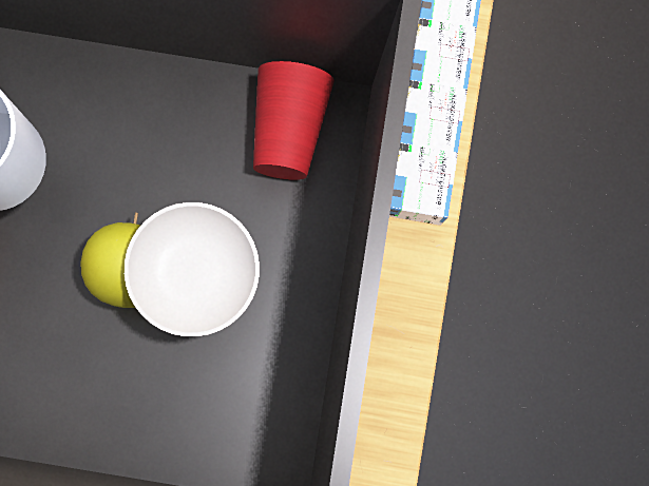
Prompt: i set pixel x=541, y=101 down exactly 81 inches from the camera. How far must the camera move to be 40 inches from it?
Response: 41 inches

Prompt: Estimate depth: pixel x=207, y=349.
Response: 36.3 inches

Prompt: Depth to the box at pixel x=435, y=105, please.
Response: 36.8 inches

